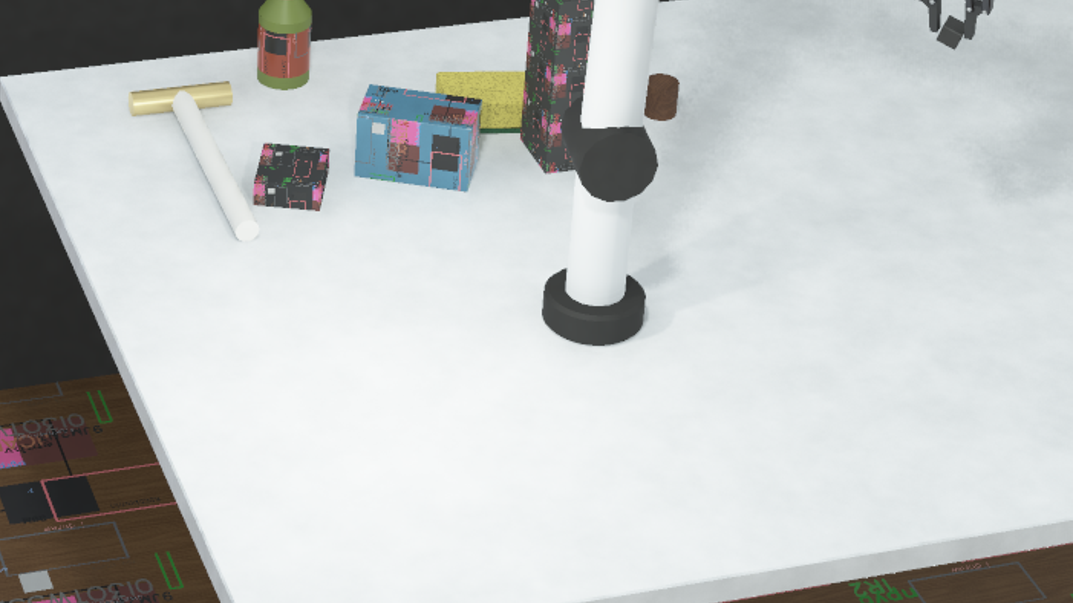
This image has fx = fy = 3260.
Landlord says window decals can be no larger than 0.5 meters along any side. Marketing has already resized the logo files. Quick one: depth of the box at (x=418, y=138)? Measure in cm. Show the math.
Real size ≈ 12.8 cm
Edges: (357, 129), (478, 146)
Apparent size = √((478 − 357)² + (146 − 129)²) = 122 px
Depth = focal length × real size / apparent size = 3260 × 12.8 / 122 = 342.0 cm
